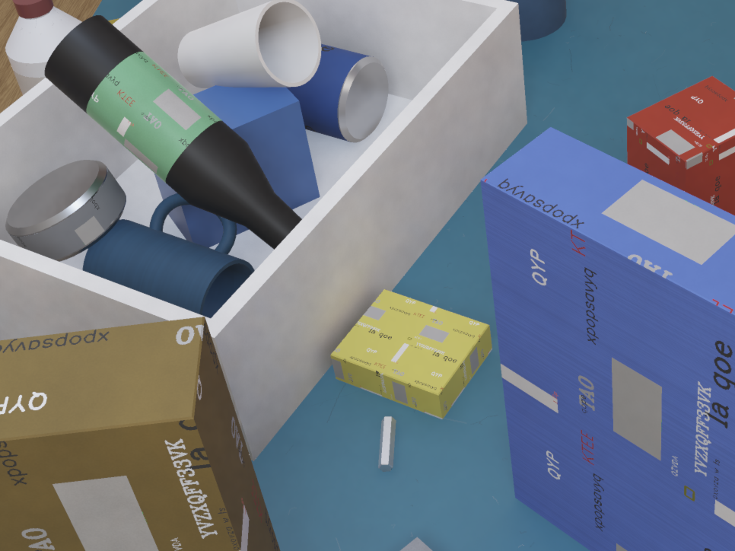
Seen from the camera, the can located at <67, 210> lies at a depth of 92.5 centimetres.
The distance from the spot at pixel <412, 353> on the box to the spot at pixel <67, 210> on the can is 26.7 centimetres.
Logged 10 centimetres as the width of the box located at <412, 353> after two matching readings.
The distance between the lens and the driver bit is 93.3 centimetres.
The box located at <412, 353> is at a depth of 97 centimetres.
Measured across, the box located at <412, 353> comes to 10 centimetres.
